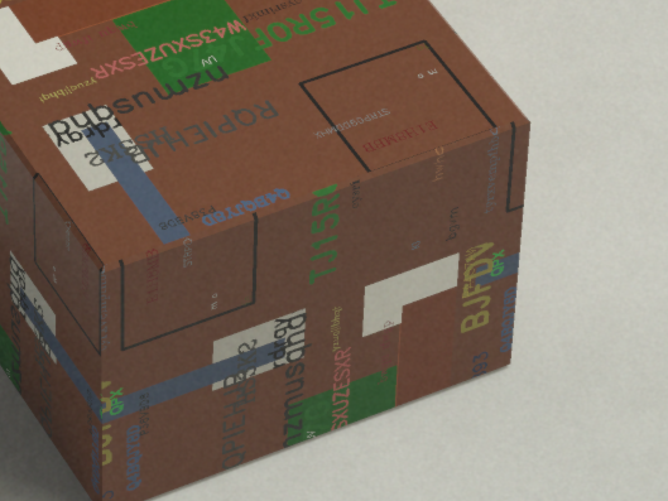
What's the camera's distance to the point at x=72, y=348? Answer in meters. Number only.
0.797

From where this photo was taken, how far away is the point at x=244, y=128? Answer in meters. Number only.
0.796

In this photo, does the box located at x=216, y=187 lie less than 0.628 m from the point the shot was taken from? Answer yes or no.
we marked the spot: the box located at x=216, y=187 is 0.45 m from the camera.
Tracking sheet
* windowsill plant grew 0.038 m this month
Yes

